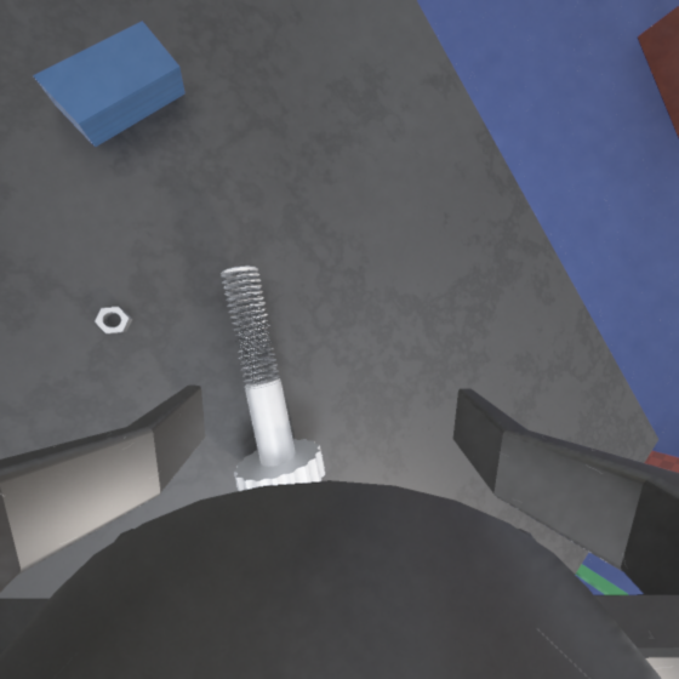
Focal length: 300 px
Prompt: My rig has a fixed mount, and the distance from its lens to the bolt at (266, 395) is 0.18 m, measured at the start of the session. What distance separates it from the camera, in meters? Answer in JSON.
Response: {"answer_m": 0.18}

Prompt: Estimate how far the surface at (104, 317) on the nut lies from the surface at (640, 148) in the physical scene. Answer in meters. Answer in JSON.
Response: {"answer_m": 2.671}

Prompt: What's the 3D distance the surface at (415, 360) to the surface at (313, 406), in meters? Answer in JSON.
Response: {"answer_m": 0.097}

